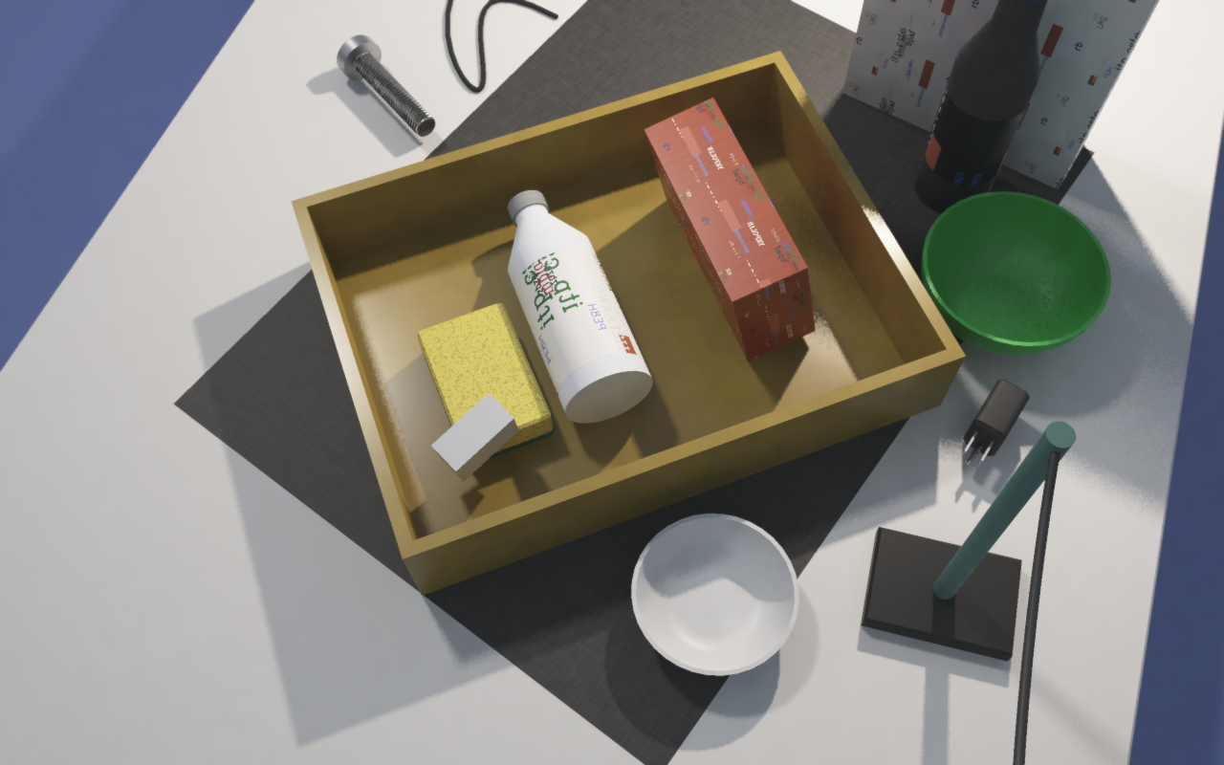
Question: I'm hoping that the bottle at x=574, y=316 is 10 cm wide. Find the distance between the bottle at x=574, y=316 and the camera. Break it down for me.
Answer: True size ~ 6.4 cm
Edges: (528, 320), (610, 287)
Apparent size = sqrt((610 - 528)**2 + (320 - 287)**2) = 88 px
Focal length ~ 1160 px
Distance = focal length * true size / apparent size = 1160 * 6.4 / 88 = 84.4 cm
